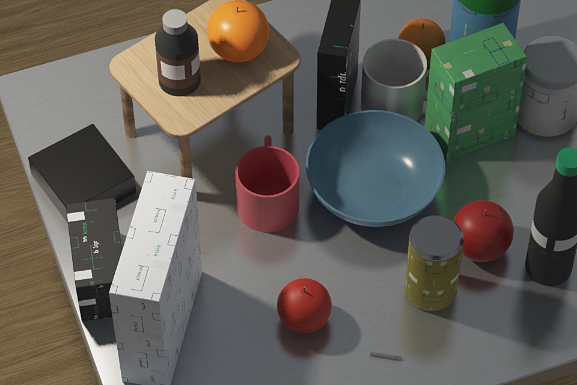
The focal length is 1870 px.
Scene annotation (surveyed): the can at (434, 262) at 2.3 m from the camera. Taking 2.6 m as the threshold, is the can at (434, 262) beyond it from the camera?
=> no
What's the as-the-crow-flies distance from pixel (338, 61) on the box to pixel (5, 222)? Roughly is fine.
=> roughly 1.1 m
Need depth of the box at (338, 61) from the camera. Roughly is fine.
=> roughly 2.4 m
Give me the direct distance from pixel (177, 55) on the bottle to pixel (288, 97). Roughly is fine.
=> roughly 0.2 m
